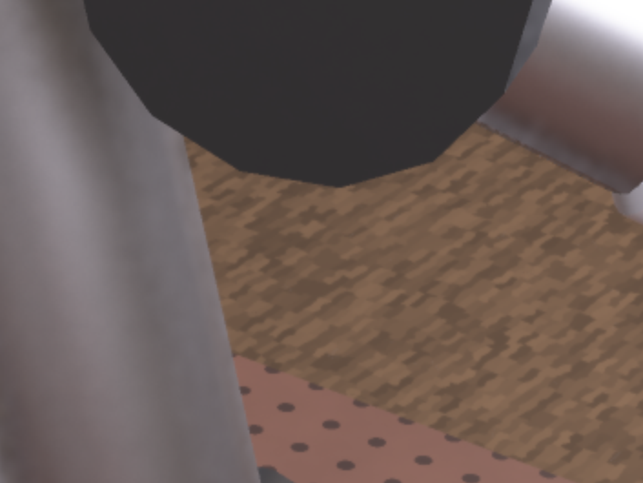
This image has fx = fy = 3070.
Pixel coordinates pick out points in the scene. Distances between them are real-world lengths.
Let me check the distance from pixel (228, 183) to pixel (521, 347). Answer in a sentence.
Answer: In the real scene, pixel (228, 183) and pixel (521, 347) are separated by 382mm, point to point.
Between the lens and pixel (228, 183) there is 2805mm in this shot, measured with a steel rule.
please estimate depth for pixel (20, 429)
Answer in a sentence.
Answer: Pixel (20, 429) has a depth from the camera of 713mm.
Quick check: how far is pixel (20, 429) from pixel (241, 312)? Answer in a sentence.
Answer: From pixel (20, 429) to pixel (241, 312) it is 1875mm.
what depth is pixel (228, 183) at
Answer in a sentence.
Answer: Pixel (228, 183) is at a depth of 2805mm.
